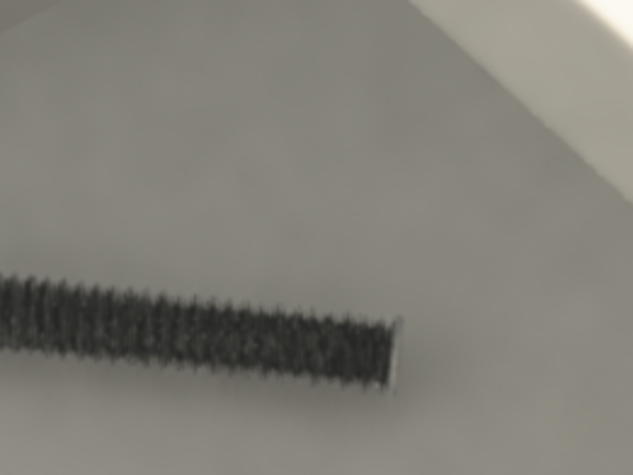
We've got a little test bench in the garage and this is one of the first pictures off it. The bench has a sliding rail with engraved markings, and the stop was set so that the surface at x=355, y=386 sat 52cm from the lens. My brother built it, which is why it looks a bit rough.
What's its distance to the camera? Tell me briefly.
The camera sees the surface at x=355, y=386 at a depth of 52cm.
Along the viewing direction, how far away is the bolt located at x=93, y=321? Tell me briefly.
The z-distance from the camera to the bolt located at x=93, y=321 is 50.7cm.
